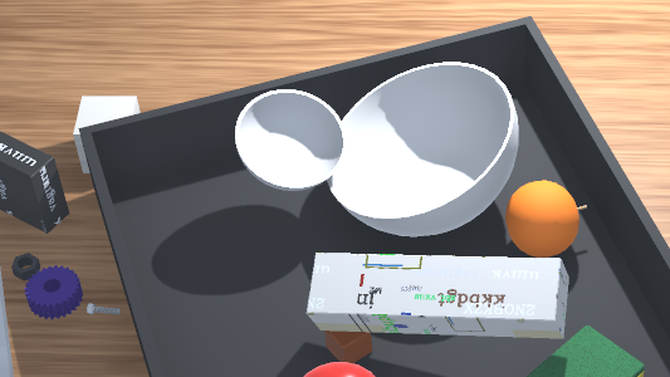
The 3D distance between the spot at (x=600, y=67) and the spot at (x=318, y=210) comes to 31 centimeters.
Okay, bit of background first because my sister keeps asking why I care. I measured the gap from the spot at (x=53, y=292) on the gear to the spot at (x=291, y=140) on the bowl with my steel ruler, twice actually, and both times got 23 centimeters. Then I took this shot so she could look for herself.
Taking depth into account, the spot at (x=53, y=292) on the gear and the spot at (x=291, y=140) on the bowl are 23 centimeters apart.
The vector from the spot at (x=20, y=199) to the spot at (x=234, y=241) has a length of 18 centimeters.
